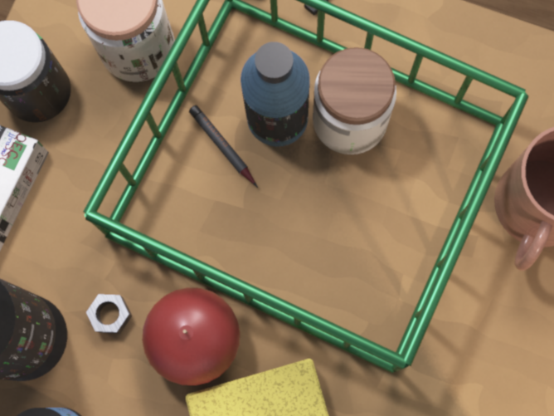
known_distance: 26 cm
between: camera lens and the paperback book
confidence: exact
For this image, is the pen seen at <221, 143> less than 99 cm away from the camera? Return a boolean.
True
